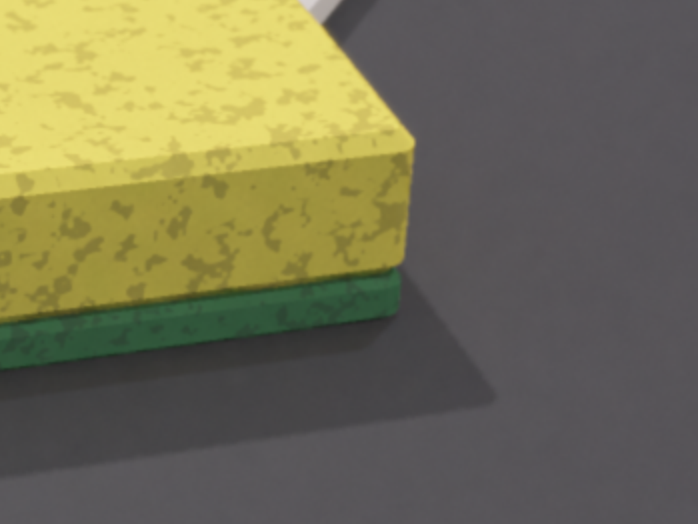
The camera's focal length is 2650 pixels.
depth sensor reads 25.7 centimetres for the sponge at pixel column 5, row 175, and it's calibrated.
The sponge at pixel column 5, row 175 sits 25.7 centimetres from the camera.
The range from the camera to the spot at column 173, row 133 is 26.7 centimetres.
